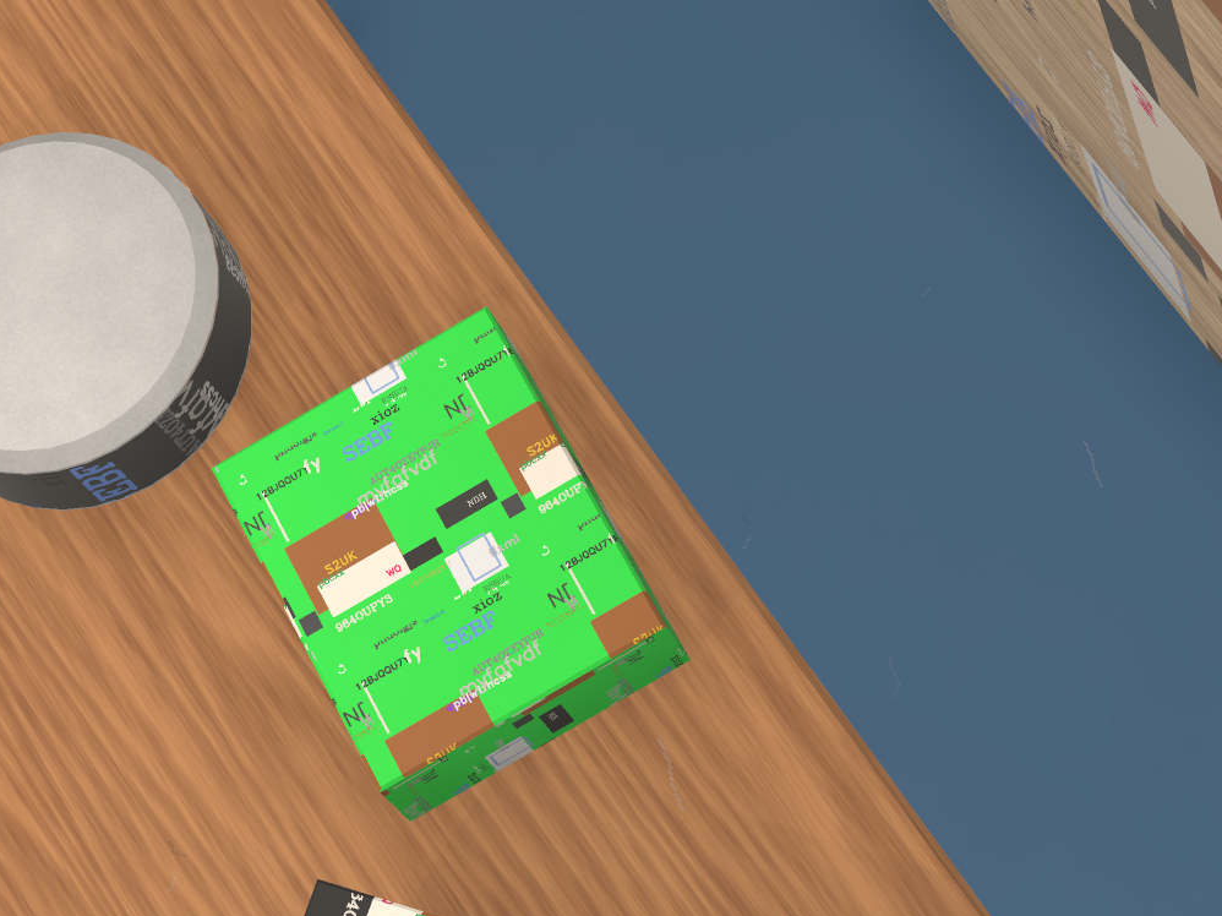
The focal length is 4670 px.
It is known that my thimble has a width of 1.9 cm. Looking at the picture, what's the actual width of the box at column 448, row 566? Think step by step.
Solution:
Depth ≈ 104.5 cm
Opposite edges: (304, 644), (592, 483)
Span in the image = √((592 - 304)² + (644 - 483)²) = 330 px
True span = depth · span in the image / focal length = 104.5 · 330 / 4670 = 7.4 cm
